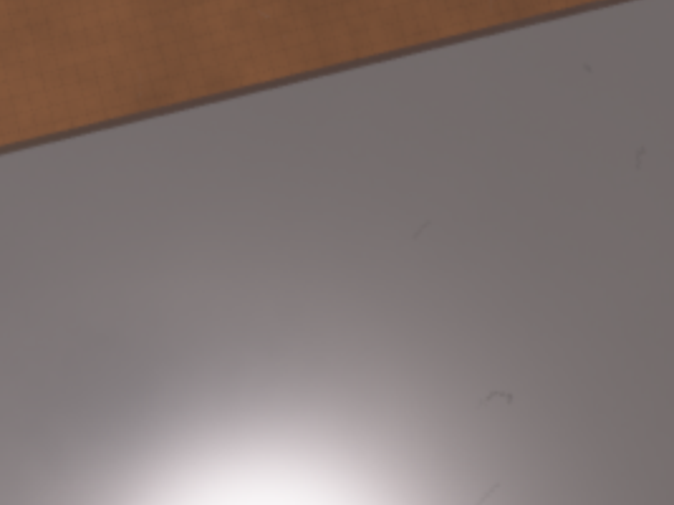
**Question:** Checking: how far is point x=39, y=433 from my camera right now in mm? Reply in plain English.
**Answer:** The camera depth at point x=39, y=433 is 135 millimetres.

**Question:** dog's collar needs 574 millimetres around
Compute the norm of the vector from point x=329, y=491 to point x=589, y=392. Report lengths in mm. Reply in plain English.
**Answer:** The 3D distance between point x=329, y=491 and point x=589, y=392 comes to 38 millimetres.

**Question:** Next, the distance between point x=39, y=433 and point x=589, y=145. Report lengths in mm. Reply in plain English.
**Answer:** As the crow flies, point x=39, y=433 to point x=589, y=145 is 87 millimetres.

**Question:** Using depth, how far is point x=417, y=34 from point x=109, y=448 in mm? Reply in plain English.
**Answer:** Taking depth into account, point x=417, y=34 and point x=109, y=448 are 724 millimetres apart.

